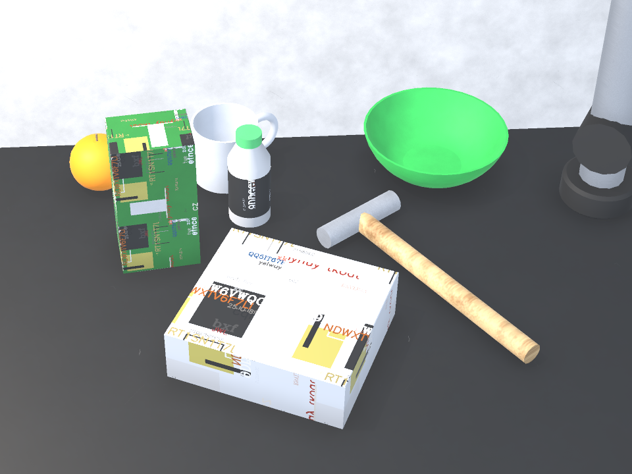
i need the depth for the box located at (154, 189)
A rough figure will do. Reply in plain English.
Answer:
Its depth is about 1.4 meters.
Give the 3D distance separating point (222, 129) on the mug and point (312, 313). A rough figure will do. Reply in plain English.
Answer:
I get 0.4 meters.
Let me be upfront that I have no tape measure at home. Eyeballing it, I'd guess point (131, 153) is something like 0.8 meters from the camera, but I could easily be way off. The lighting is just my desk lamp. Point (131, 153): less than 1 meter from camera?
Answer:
no
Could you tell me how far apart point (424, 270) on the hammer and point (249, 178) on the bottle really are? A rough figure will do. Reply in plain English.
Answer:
It's about 0.2 meters.
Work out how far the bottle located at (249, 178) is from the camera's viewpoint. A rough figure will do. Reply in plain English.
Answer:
I'd say 1.4 meters.
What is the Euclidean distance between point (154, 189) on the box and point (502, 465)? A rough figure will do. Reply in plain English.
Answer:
Just about 0.5 meters.
